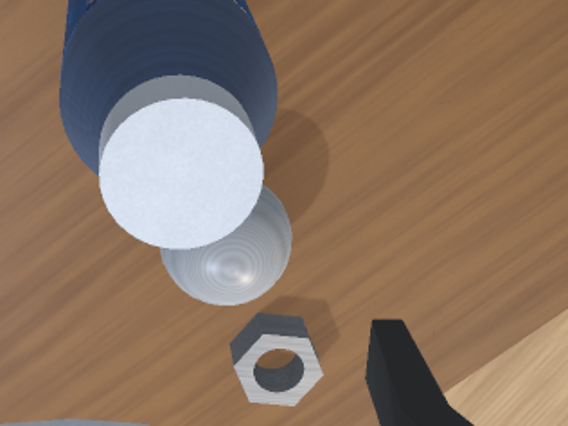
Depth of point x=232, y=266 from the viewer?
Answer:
32.4cm
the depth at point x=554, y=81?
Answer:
35.8cm
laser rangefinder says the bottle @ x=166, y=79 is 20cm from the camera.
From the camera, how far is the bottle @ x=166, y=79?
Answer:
20cm
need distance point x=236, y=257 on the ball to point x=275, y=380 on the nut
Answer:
7cm
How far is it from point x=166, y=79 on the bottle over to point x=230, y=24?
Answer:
2.9cm
